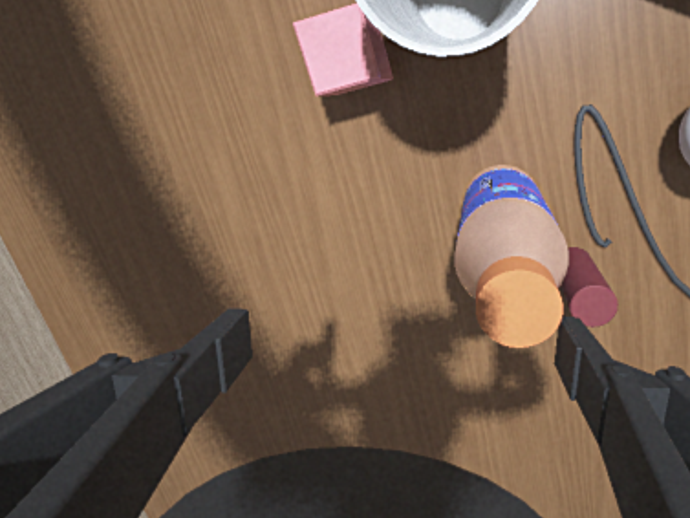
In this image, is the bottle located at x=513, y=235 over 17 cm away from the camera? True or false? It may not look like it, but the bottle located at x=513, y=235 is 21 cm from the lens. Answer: true
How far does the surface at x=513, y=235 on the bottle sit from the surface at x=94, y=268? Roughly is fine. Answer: about 44 cm
